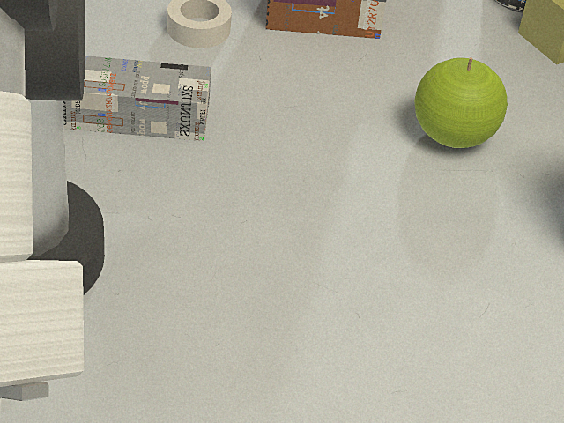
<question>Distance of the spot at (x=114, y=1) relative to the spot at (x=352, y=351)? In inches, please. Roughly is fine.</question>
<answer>16 inches</answer>
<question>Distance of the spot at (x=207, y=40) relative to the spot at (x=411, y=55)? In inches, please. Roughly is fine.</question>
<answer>7 inches</answer>
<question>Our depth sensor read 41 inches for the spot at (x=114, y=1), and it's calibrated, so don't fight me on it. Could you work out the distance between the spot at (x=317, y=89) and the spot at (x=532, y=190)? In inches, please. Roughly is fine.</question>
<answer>7 inches</answer>
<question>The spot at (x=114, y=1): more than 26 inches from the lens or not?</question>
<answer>Yes</answer>
